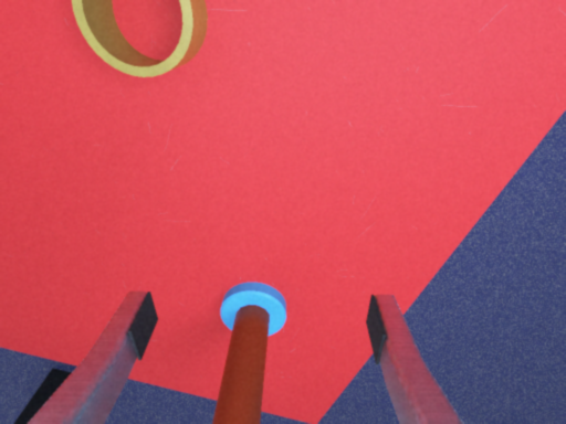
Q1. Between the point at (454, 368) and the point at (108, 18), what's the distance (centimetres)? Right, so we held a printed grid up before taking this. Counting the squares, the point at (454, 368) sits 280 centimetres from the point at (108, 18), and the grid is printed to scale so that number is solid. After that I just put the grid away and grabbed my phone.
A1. 280 centimetres

